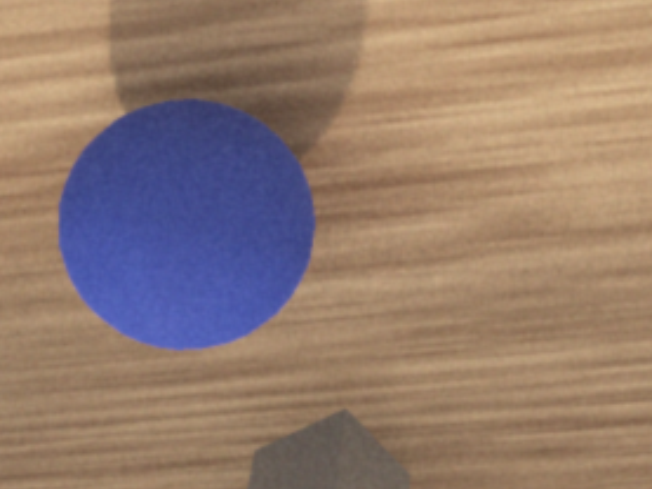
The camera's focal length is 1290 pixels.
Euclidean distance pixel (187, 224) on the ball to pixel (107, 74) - 4.1 cm
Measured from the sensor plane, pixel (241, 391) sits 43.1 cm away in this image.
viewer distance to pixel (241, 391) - 43.1 cm
